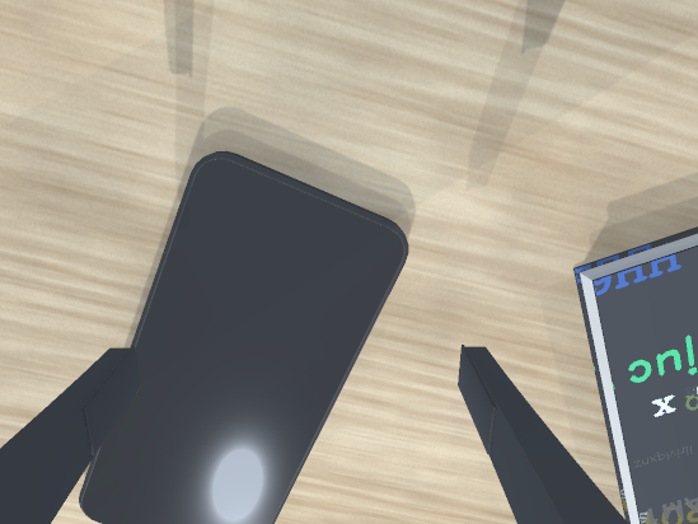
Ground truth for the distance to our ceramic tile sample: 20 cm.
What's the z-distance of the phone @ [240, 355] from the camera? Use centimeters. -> about 16.8 cm
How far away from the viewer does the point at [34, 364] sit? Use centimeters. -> about 17.3 cm
